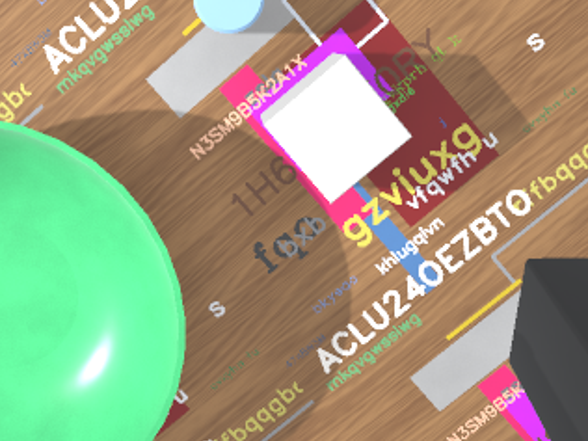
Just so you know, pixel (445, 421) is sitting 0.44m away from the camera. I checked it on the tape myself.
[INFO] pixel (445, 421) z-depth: 0.44m
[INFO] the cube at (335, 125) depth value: 0.35m
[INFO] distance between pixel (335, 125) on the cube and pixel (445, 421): 0.18m
